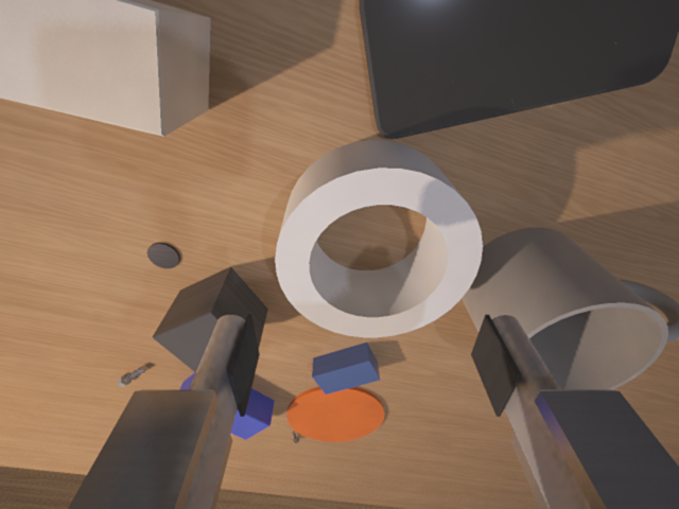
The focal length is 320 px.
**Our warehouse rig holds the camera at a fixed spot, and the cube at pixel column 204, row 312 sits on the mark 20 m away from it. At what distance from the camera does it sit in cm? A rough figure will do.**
That 20 m doesn't fit this picture. I'd estimate 20 cm.

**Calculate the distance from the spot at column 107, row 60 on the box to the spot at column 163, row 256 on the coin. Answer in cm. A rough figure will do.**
14 cm

